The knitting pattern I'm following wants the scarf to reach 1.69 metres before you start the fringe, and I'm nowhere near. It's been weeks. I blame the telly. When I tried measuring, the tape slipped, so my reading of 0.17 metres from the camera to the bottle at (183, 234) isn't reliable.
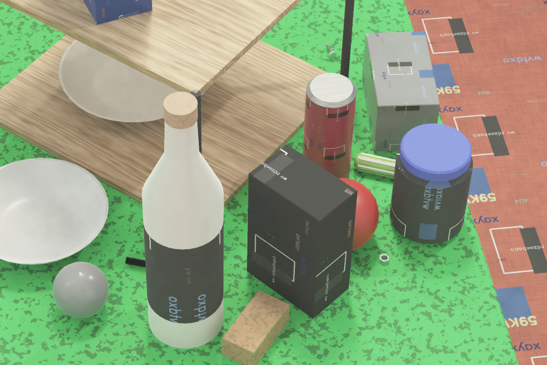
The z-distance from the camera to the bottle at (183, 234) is 1.46 metres.
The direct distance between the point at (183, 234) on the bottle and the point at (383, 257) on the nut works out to 0.29 metres.
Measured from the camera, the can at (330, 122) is 1.65 metres away.
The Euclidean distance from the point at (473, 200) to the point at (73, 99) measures 1.23 metres.
